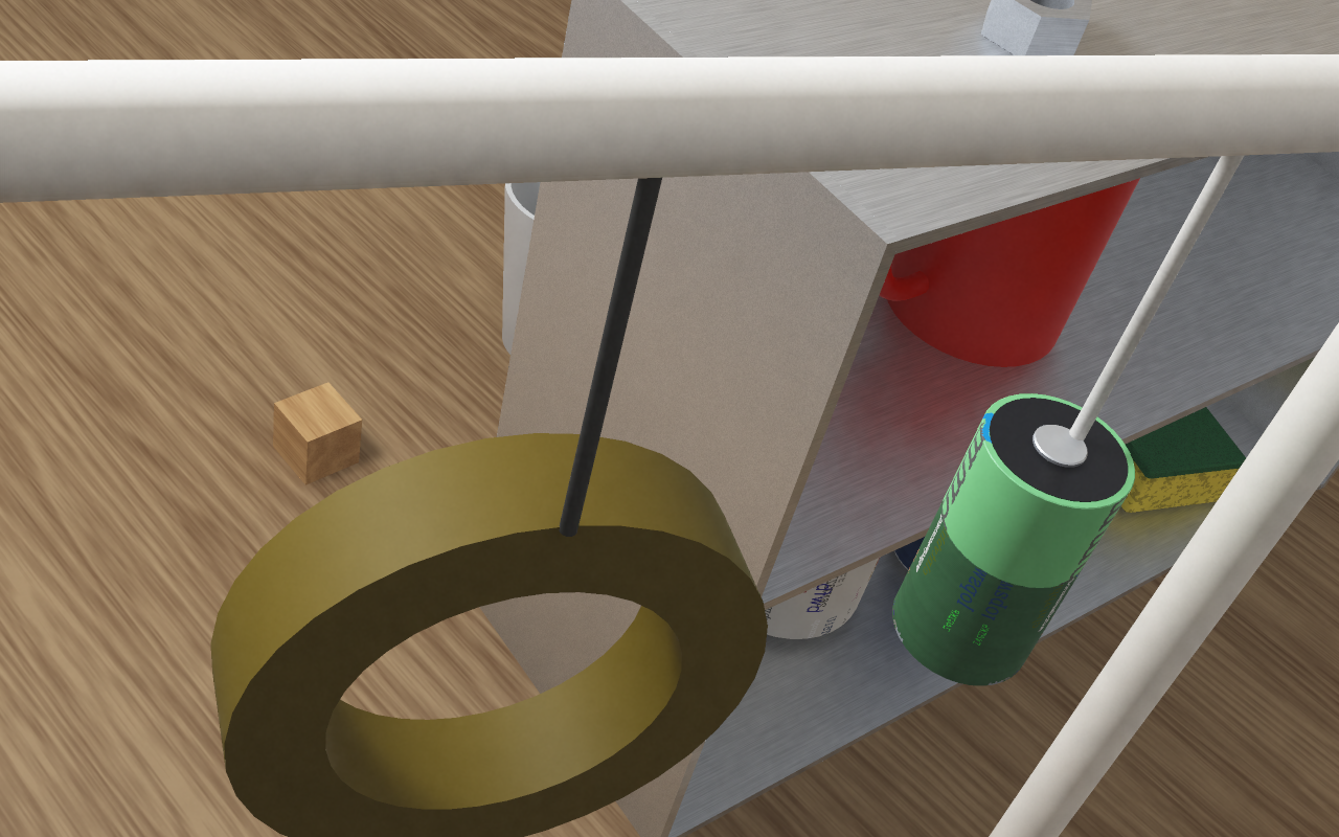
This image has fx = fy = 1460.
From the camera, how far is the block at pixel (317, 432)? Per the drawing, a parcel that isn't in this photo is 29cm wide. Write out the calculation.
Physical size ≈ 4.7 cm
Edges: (276, 450), (357, 415)
Size in pixels = √((357 - 276)² + (450 - 415)²) = 88 px
Distance = focal length × physical size / size in pixels = 1460 × 4.7 / 88 = 78.0 cm
